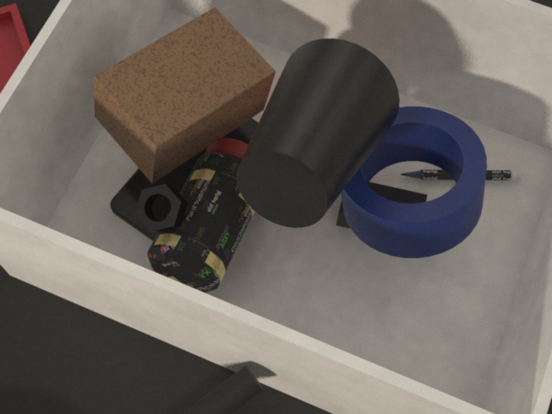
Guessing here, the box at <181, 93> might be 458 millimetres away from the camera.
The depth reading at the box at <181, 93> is 613 millimetres.
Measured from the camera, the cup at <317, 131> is 514 millimetres away.
